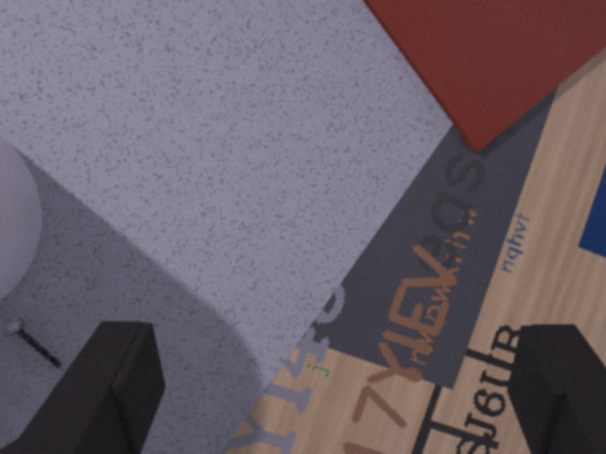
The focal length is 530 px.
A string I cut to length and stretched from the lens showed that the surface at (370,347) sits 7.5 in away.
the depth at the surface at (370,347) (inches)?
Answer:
That's 7.5 in.
